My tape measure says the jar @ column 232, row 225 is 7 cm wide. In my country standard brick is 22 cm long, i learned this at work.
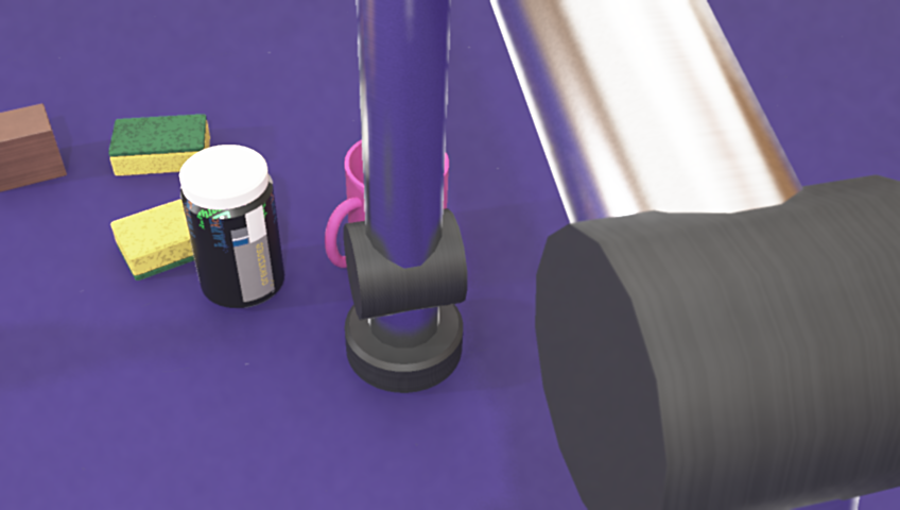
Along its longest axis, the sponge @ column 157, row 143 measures 10 cm.
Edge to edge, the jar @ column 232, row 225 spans 7 cm.
